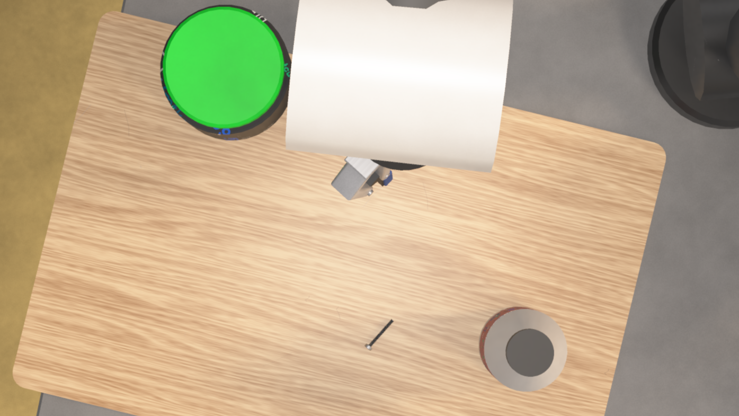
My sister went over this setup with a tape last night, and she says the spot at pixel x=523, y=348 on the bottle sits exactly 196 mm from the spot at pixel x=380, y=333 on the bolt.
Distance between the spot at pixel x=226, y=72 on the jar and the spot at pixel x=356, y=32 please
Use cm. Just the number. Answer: 40.2
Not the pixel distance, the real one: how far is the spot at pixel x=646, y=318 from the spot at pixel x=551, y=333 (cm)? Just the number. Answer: 16.4
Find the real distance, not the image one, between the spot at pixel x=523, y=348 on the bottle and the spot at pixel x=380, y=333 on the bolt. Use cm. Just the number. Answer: 19.6
